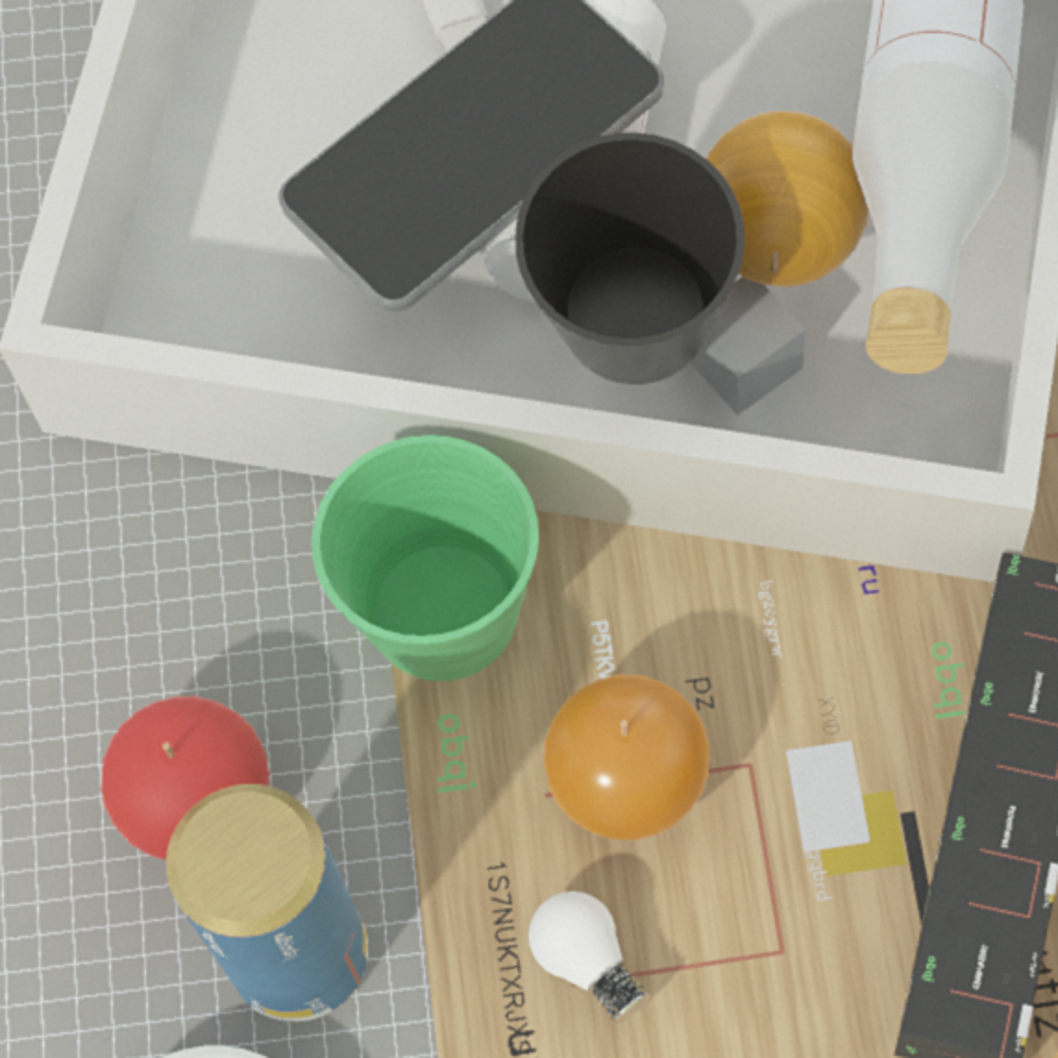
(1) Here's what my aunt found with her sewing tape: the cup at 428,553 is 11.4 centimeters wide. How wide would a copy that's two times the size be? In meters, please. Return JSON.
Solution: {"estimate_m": 0.228}
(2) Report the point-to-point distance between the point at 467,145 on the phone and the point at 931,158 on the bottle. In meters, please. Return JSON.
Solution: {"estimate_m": 0.256}
